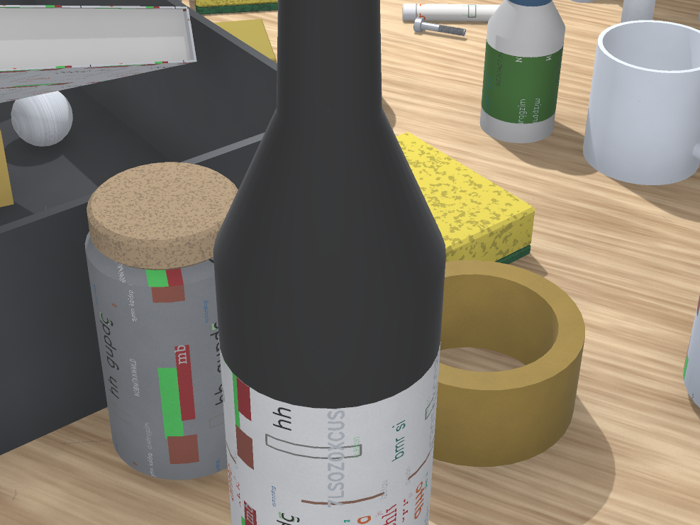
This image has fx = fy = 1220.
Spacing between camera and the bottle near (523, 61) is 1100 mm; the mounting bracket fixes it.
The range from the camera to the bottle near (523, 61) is 1100 mm.
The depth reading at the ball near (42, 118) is 1093 mm.
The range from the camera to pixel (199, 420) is 754 mm.
